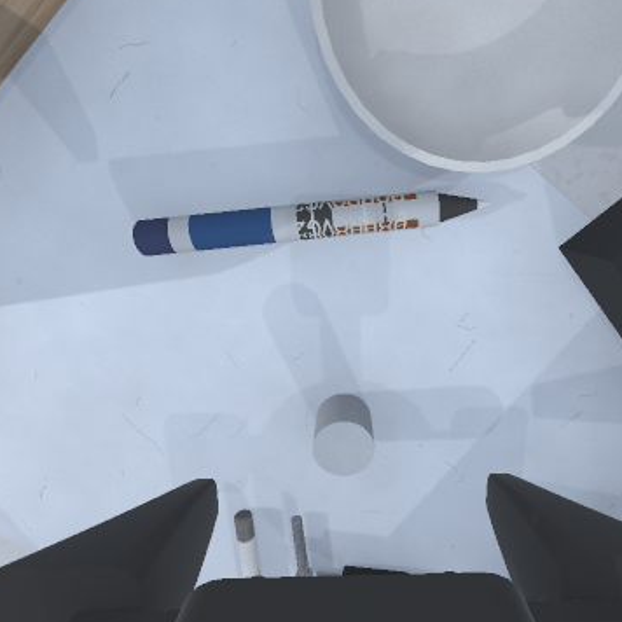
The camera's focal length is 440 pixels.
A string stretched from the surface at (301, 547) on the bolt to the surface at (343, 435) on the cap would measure 70 mm.
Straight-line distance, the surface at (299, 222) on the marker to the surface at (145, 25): 77 mm.
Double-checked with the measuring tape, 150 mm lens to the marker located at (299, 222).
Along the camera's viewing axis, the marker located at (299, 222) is 150 mm out.
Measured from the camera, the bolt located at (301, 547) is 192 mm away.
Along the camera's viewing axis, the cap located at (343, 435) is 157 mm out.
